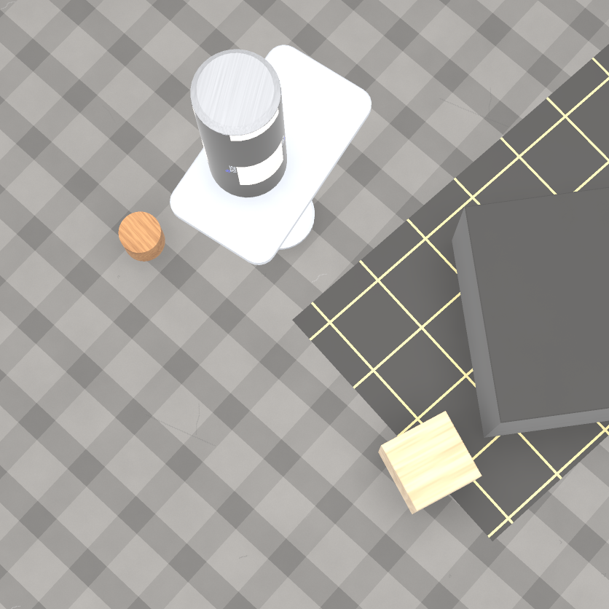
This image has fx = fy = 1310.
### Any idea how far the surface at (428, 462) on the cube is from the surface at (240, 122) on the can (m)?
0.322

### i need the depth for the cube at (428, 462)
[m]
0.952

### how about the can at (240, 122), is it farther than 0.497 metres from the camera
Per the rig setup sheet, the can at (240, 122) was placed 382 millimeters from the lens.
no

